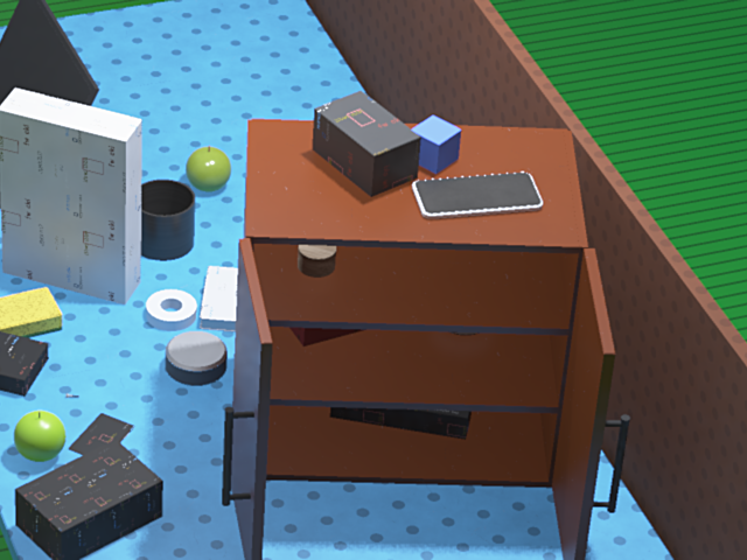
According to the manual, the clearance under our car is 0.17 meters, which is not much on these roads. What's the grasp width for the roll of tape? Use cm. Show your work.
Distance from the camera ≈ 384.7 cm
Edge pixels: (146, 310), (195, 310)
Size in the image = 195 - 146 = 49 px
Focal length ≈ 2750 px
Actual size = distance from the camera · size in the image / focal length = 384.7 · 49 / 2750 = 6.9 cm
